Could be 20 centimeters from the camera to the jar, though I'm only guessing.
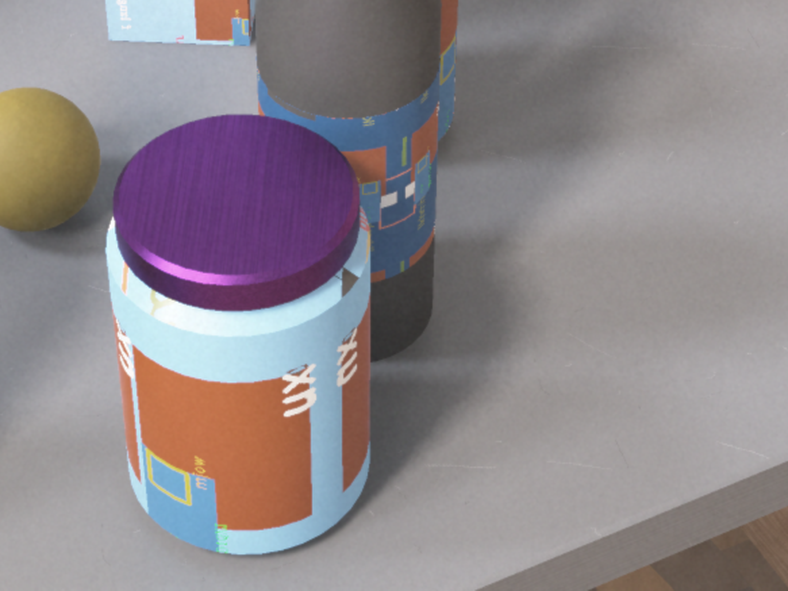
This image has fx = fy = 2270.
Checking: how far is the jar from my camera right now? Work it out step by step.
Actual span ~ 7.8 cm
Endpoints: (115, 334), (369, 334)
Span in the image = 369 - 115 = 254 px
Distance = focal length * actual span / span in the image = 2270 * 7.8 / 254 = 69.7 cm
